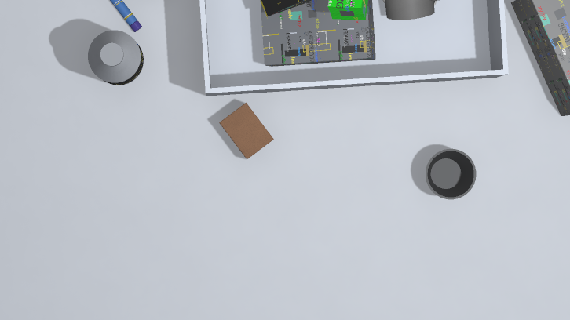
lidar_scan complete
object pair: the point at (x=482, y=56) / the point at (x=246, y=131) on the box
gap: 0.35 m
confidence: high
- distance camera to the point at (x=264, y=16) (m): 3.72
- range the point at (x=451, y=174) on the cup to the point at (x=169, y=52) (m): 0.43
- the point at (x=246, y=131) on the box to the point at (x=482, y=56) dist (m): 0.35
